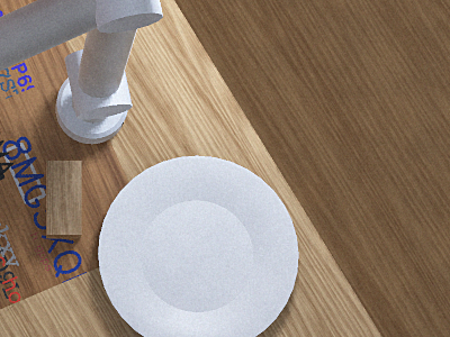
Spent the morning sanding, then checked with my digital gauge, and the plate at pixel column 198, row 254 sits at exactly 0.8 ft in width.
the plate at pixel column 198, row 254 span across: 0.8 ft.
